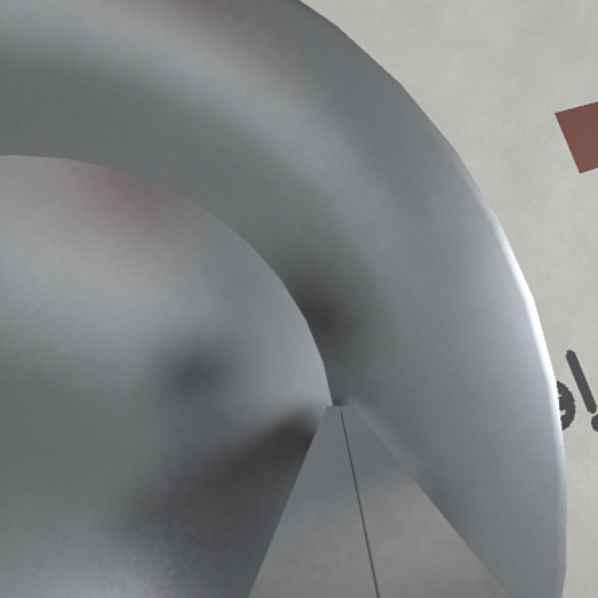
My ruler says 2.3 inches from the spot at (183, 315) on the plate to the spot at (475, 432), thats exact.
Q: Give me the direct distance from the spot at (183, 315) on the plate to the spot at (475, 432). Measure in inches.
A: 2.3
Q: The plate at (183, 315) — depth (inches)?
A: 2.8
